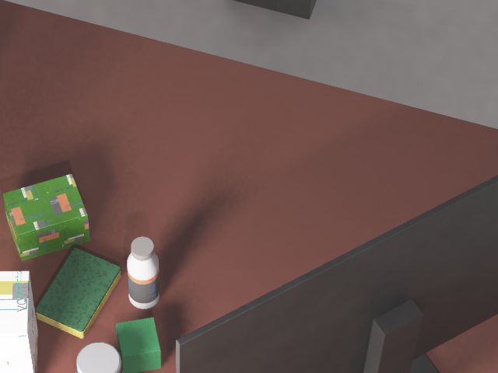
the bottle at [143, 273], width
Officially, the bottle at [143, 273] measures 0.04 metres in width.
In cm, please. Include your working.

Physical size = 4.0 cm (given)
No estimate is needed, so the answer is 4.0 cm.
